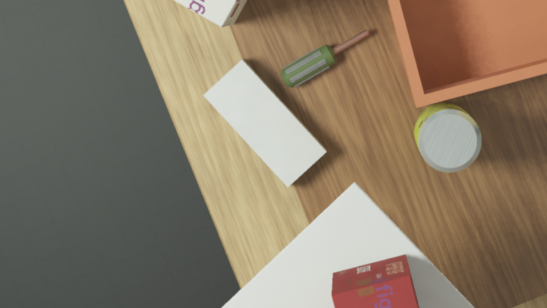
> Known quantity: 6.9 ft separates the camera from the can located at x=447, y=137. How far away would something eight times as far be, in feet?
55.2
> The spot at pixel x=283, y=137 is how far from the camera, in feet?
7.3
